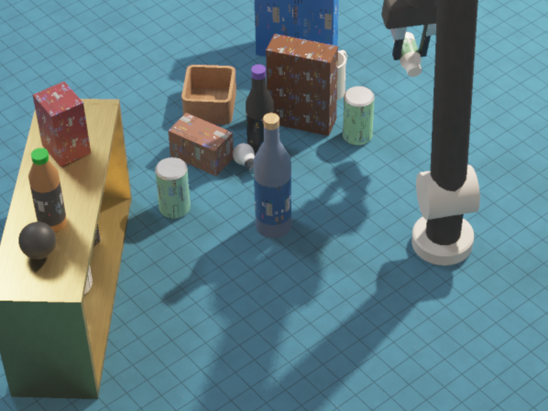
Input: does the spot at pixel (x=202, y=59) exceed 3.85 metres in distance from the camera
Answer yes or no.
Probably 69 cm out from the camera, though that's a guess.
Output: No
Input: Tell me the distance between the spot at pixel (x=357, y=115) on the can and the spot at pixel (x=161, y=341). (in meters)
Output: 0.68
